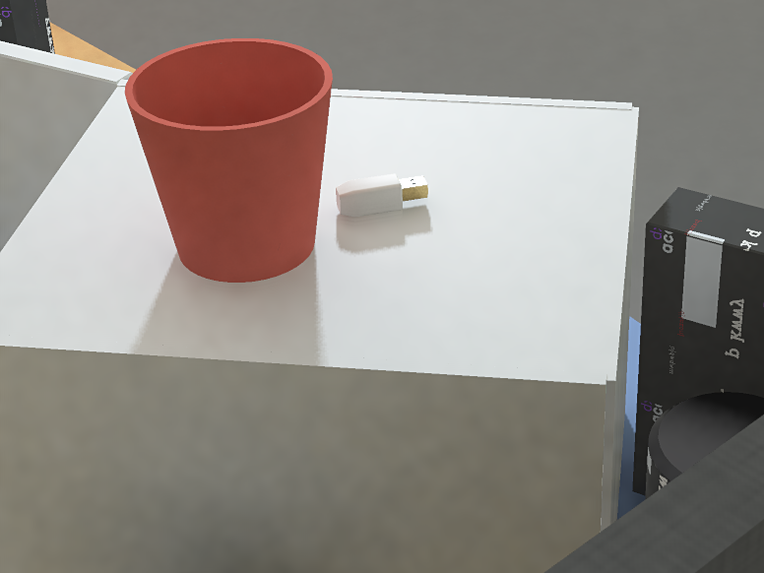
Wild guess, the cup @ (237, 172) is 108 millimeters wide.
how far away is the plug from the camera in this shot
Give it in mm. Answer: 678 millimeters
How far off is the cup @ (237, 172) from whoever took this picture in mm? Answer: 603 millimeters
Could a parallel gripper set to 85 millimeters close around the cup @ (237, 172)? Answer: yes
